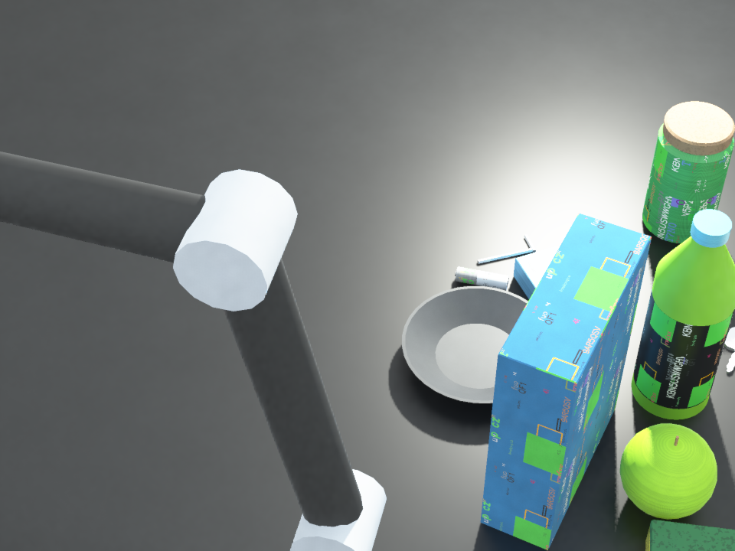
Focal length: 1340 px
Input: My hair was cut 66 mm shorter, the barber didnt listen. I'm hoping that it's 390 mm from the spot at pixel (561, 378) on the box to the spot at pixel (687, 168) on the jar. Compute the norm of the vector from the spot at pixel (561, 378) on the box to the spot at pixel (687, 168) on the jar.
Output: 397 mm.
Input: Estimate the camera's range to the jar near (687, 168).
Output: 1251 mm.
